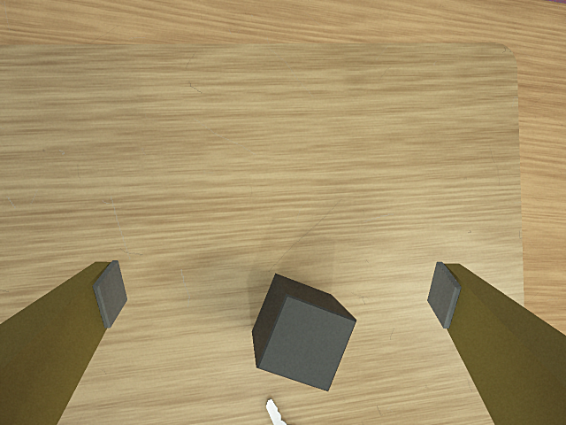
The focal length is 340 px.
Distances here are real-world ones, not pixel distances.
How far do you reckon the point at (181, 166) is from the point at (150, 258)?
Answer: Roughly 6.2cm.
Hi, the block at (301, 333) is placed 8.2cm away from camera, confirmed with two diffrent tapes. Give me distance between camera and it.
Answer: It's 8.2cm.
